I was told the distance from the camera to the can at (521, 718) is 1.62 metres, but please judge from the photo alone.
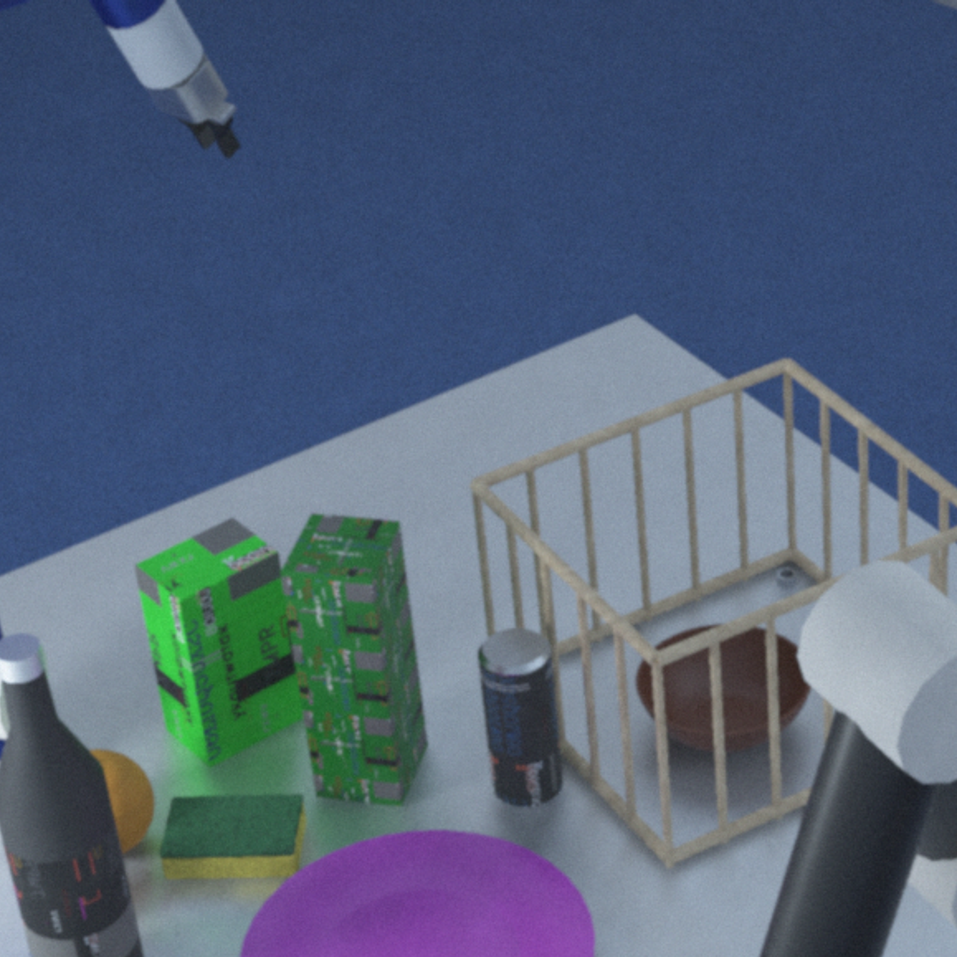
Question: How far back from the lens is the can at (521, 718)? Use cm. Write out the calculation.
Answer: Actual span: about 5.1 cm
Edge pixels: (485, 721), (556, 715)
Span in pixels = sqrt((556 - 485)^2 + (721 - 715)^2) = 71 px
Focal length: about 2950 px
Distance = focal length * actual span / span in pixels = 2950 * 5.1 / 71 = 211.9 cm
